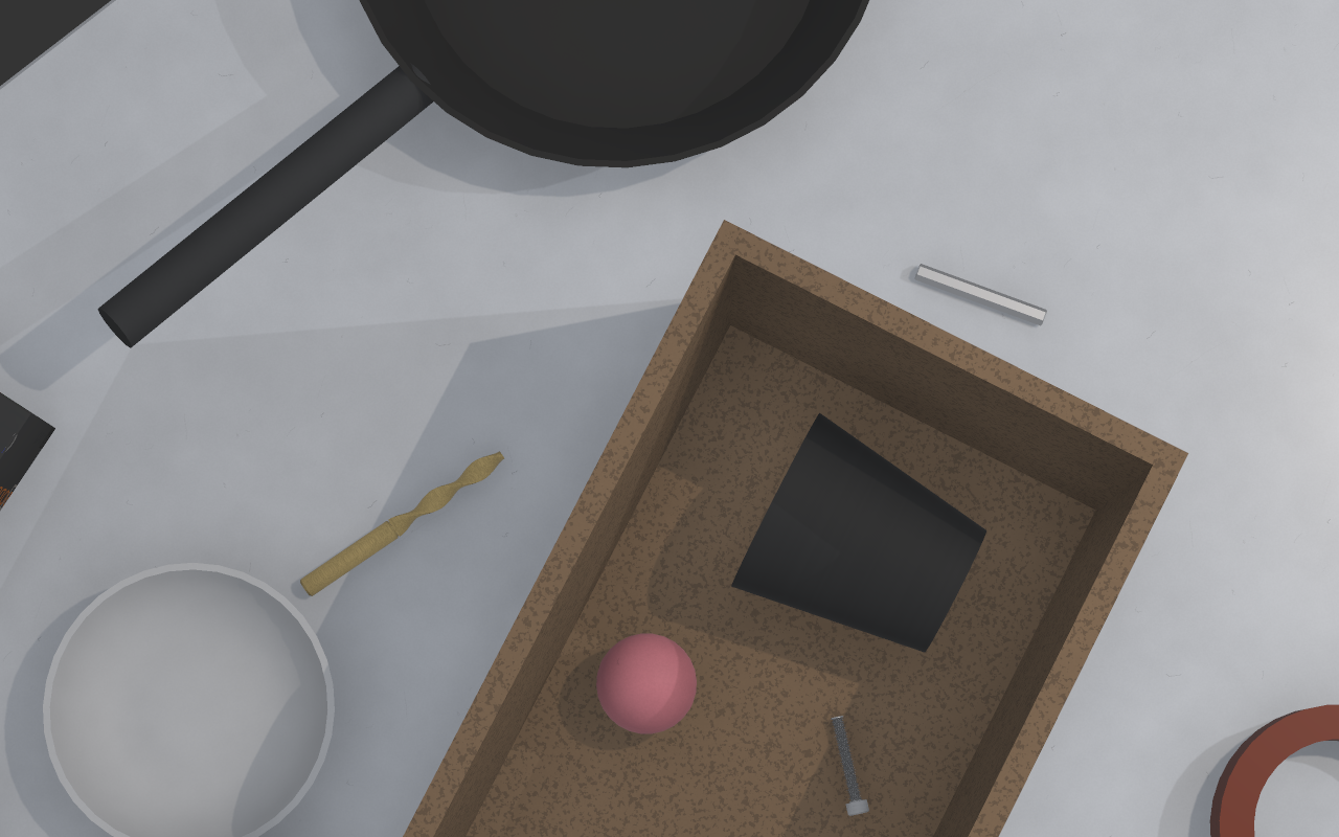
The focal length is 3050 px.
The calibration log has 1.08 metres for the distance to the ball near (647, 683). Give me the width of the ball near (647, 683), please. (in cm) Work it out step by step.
Distance from the camera: about 108.0 cm (as stated)
Opposite edges: (596, 683), (696, 683)
Span in pixels = 696 - 596 = 100 px
Actual span = distance from the camera * span in pixels / focal length = 108.0 * 100 / 3050 = 3.5 cm
